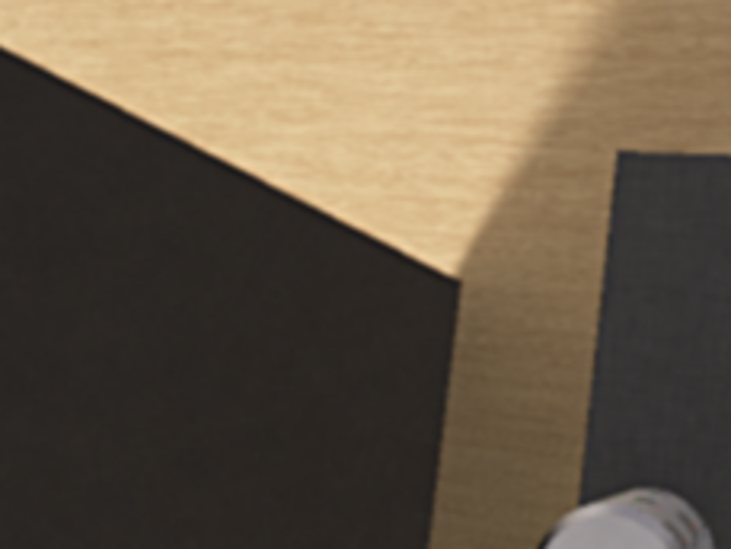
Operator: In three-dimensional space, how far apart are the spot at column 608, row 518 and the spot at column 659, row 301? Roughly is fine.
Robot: About 16 cm
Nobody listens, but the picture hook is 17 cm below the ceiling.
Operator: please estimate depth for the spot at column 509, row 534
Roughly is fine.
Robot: About 109 cm
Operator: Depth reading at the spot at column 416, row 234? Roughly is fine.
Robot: About 122 cm
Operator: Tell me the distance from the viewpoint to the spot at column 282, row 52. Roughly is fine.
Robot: About 136 cm
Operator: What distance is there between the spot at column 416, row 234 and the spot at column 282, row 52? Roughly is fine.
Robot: About 35 cm
